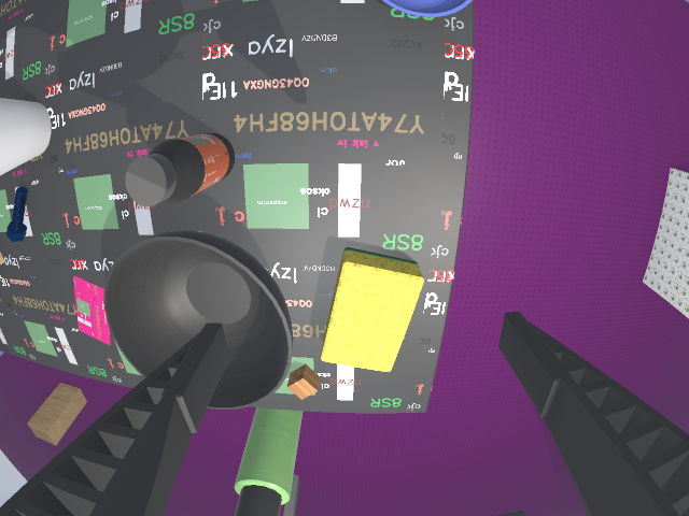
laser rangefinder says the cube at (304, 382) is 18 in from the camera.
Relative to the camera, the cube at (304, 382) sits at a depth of 18 in.
